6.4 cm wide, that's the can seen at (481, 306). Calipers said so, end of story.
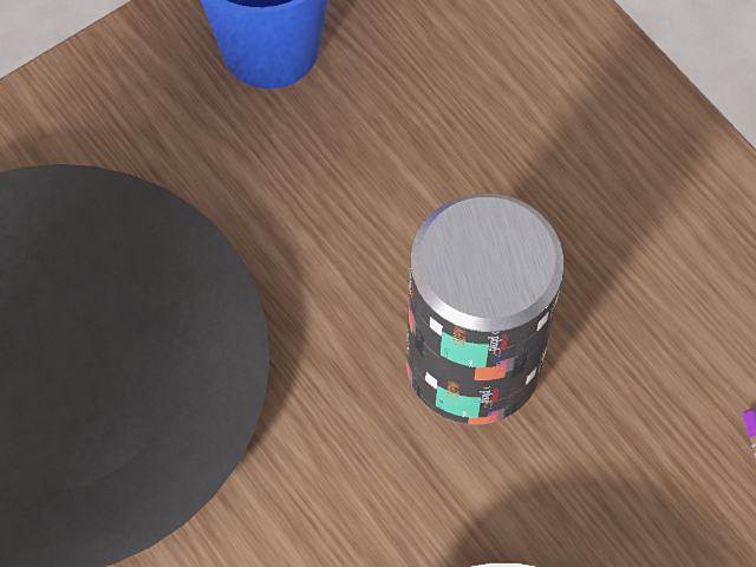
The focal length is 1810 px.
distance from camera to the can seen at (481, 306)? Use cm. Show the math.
Actual size ~ 6.4 cm (from the question)
Endpoints: (409, 306), (553, 312)
Size in pixels = sqrt((553 - 409)**2 + (312 - 306)**2) = 144 px
Depth = focal length * actual size / size in pixels = 1810 * 6.4 / 144 = 80.4 cm
